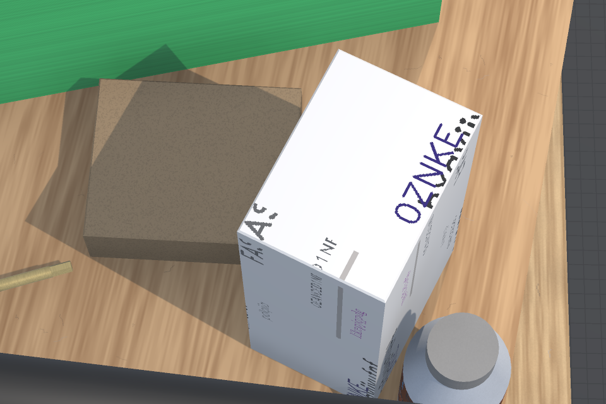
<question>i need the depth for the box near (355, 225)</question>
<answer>Its depth is about 706 mm.</answer>
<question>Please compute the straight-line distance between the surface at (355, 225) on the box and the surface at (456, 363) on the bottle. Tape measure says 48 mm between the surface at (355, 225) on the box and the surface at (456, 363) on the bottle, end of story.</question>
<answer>It comes to 48 mm.</answer>
